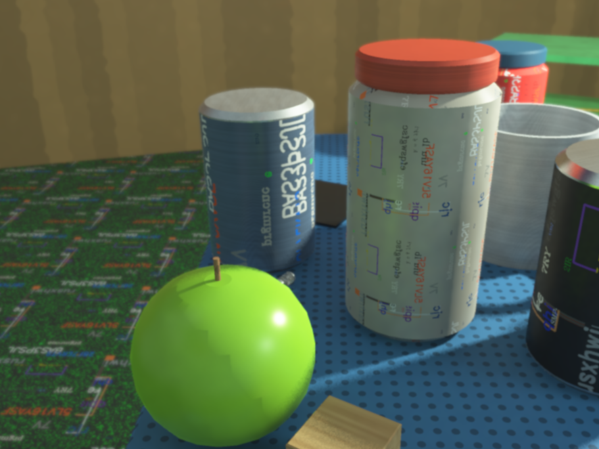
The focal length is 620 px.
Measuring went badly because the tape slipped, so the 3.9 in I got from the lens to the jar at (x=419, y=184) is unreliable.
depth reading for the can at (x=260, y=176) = 14.9 in
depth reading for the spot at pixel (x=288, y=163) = 15 in
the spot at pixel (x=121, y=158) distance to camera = 133.6 in
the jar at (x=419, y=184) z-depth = 11.6 in
